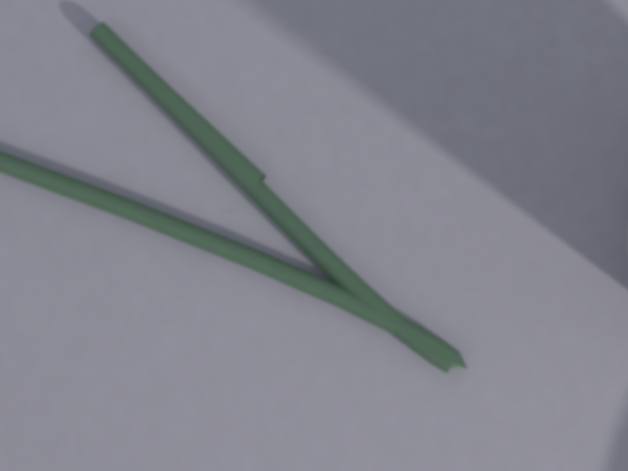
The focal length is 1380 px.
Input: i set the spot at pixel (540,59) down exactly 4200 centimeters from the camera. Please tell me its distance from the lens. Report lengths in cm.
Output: It looks closer to 42.7 centimeters, so I'd double-check that 4200 centimeters.
